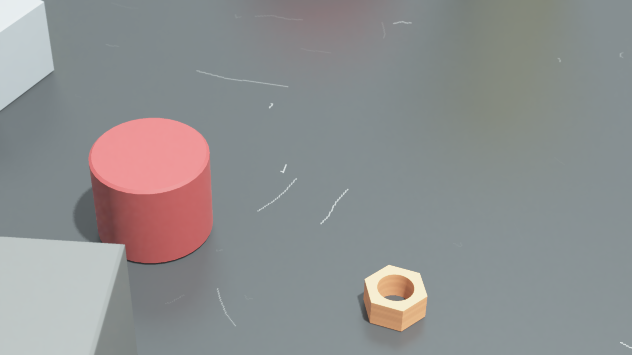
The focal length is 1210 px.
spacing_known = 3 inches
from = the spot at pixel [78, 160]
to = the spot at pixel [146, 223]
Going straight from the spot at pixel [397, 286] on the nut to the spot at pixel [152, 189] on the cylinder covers 4 inches.
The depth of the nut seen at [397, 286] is 18 inches.
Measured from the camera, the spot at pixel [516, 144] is 21 inches away.
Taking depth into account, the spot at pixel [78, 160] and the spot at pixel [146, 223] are 3 inches apart.
